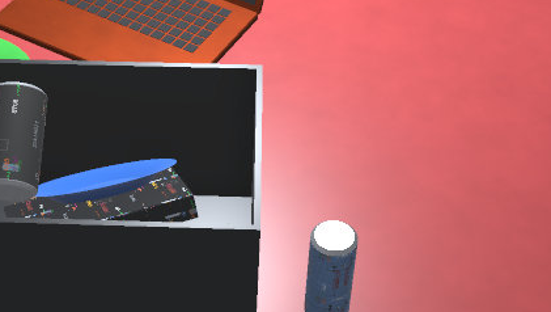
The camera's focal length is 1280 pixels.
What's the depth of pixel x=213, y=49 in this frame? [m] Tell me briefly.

Pixel x=213, y=49 is at a depth of 1.85 m.

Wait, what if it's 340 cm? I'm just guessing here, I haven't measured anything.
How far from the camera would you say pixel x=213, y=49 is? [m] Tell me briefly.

Seen from the camera, pixel x=213, y=49 lies at a depth of 1.85 m.

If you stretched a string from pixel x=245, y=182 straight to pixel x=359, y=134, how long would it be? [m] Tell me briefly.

From pixel x=245, y=182 to pixel x=359, y=134 it is 0.2 m.

